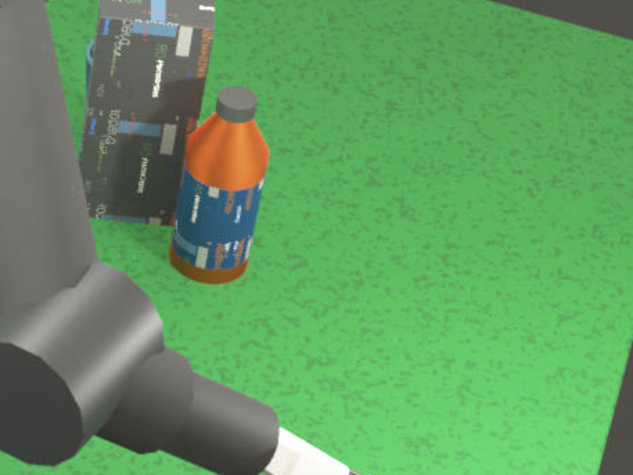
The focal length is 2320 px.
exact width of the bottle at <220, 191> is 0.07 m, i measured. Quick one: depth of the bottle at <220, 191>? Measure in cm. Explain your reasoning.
True size = 7.0 cm (given)
Endpoints: (182, 177), (261, 192)
Apparent size = sqrt((261 - 182)^2 + (192 - 177)^2) = 80 px
Depth = focal length * true size / apparent size = 2320 * 7.0 / 80 = 203.0 cm
